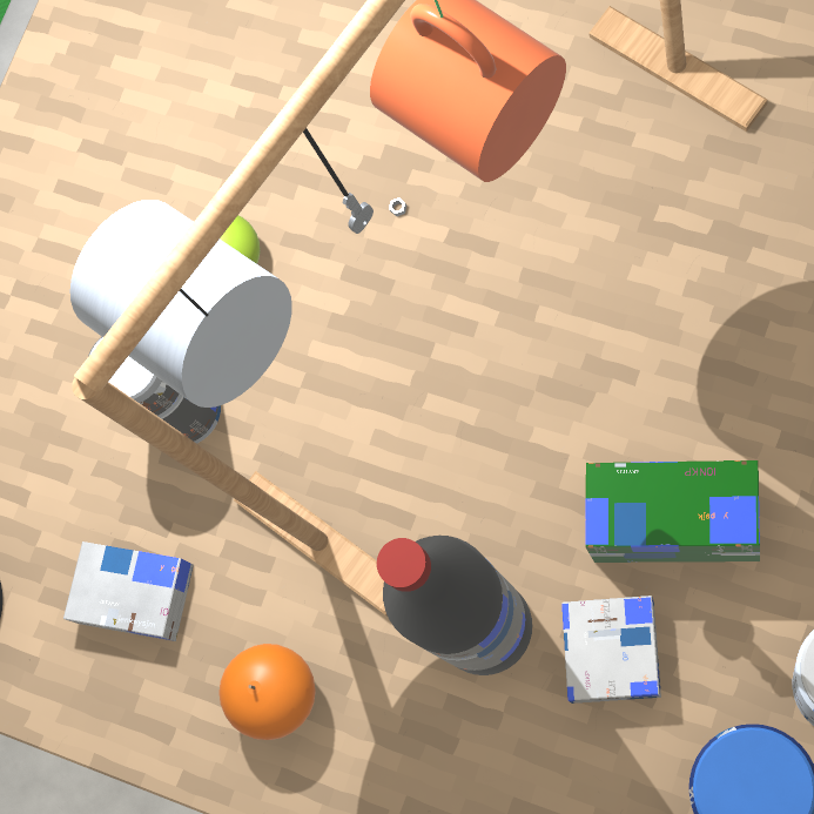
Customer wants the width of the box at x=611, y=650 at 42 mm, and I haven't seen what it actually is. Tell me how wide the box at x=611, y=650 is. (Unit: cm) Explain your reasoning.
Distance from the camera ≈ 118.3 cm
Opposite edges: (565, 652), (657, 646)
Apparent size = √((657 − 565)² + (652 − 646)²) = 92 px
Focal length ≈ 1570 px
Physical size = distance from the camera × apparent size / focal length = 118.3 × 92 / 1570 = 6.9 cm
